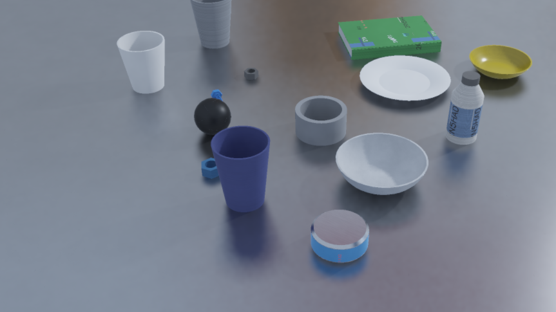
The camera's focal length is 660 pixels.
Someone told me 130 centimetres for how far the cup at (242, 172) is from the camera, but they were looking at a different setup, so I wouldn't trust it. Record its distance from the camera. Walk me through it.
Physical size ≈ 7.4 cm
Edges: (217, 168), (267, 168)
Apparent size = 267 − 217 = 50 px
Distance = focal length × physical size ÷ apparent size = 660 × 7.4 ÷ 50 = 97.7 cm
